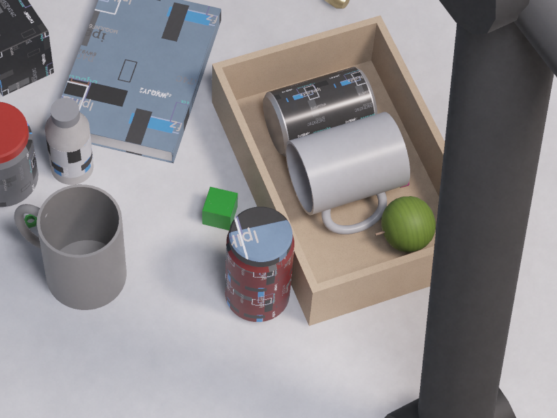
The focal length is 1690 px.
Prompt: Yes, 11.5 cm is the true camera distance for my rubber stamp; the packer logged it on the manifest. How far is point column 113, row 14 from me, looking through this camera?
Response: 193.8 cm

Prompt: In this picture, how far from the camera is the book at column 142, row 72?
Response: 189.8 cm

